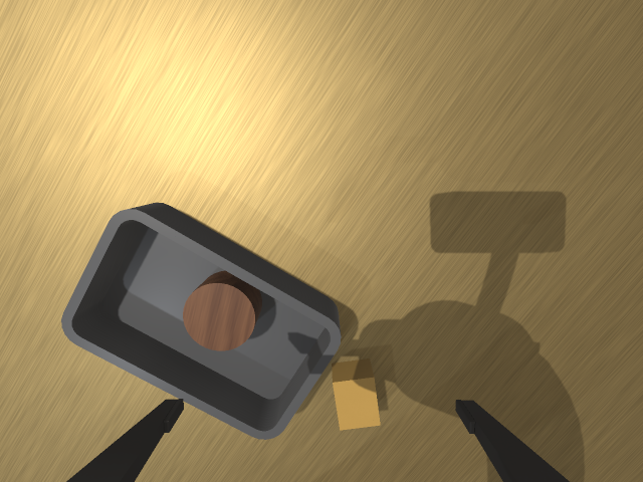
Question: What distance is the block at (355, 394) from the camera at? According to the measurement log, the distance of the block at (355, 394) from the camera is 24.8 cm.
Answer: 24.8 cm.

